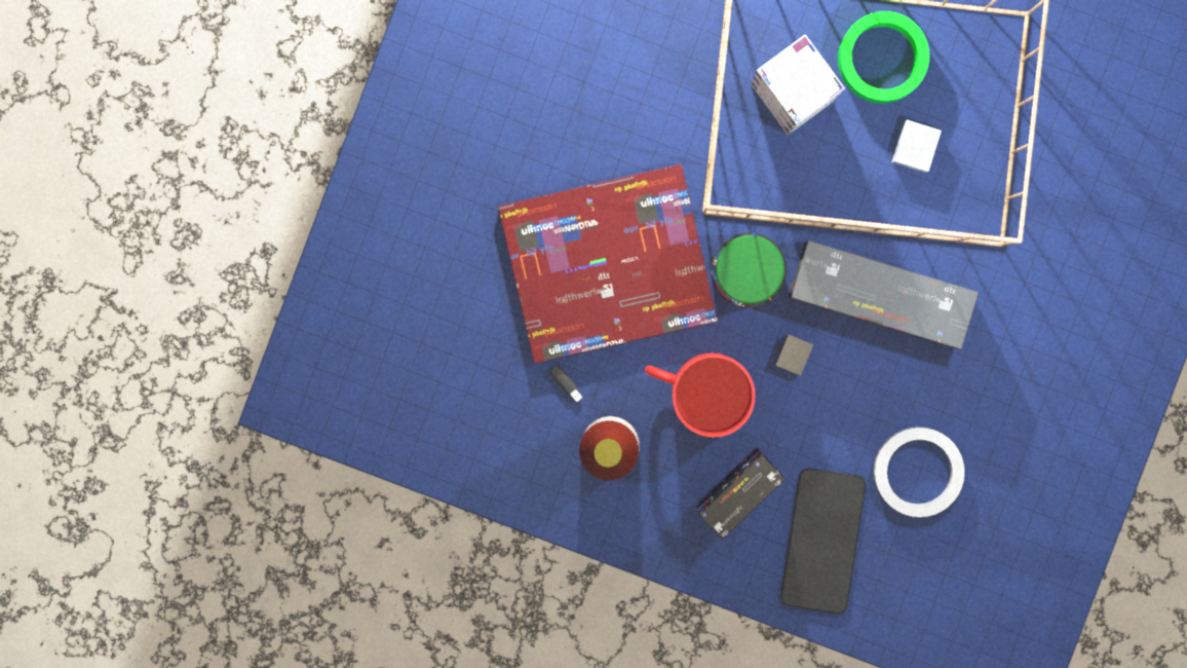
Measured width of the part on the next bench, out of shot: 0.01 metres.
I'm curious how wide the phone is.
0.08 metres
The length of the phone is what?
0.16 metres
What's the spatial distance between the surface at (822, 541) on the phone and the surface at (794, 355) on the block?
0.22 metres
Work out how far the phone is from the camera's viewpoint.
3.3 metres
